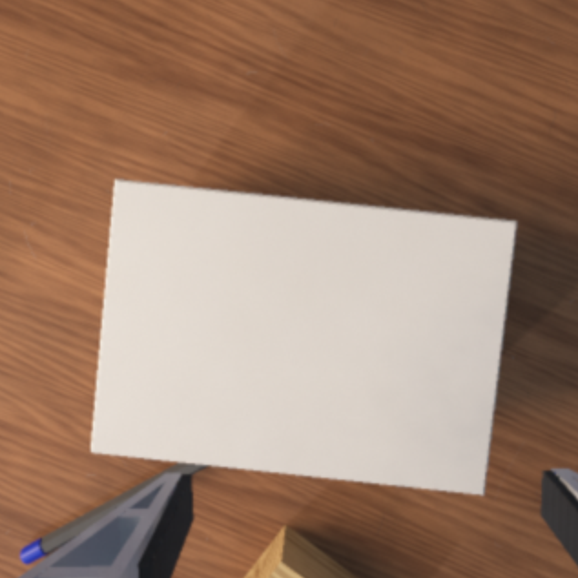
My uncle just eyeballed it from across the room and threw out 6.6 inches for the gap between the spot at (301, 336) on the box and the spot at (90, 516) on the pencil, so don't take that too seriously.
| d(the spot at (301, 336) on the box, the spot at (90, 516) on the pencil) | 6.3 inches |
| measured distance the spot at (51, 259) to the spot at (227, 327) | 5 inches |
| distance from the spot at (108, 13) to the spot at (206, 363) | 7 inches |
